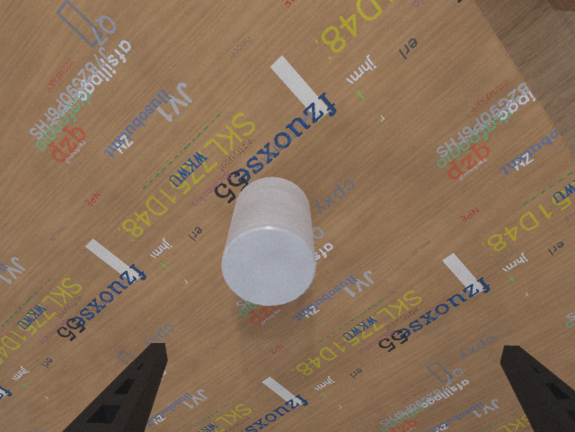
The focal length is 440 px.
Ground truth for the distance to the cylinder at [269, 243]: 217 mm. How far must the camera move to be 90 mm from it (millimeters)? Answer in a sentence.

That comes to 127 mm.

